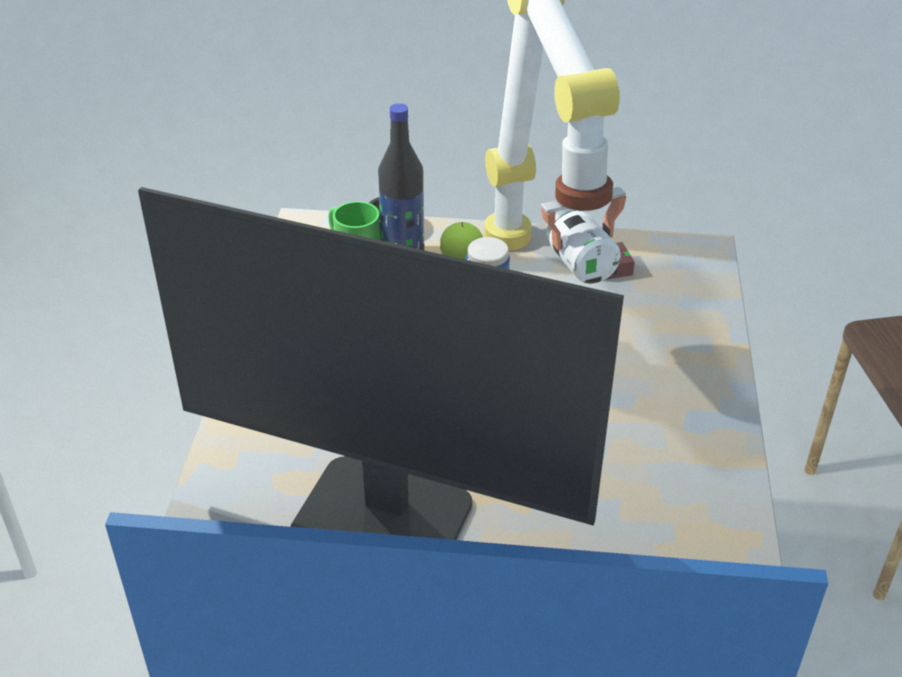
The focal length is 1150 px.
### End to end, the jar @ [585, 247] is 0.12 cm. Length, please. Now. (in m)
Roughly 0.12 meters. The 0.12 cm figure must have the wrong number or unit.

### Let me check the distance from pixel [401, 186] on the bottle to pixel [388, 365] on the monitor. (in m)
0.59 meters

